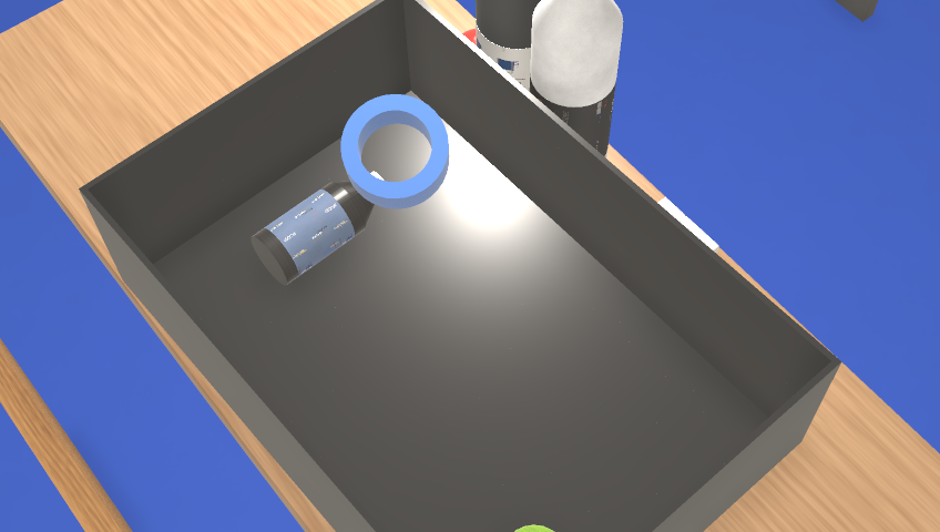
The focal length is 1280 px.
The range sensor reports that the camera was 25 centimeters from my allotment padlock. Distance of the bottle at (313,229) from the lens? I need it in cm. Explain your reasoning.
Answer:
Physical span: about 6.0 cm
Edge pixels: (298, 205), (331, 252)
Span in pixels = sqrt((331 - 298)^2 + (252 - 205)^2) = 57 px
Depth = focal length * physical span / span in pixels = 1280 * 6.0 / 57 = 134.7 cm
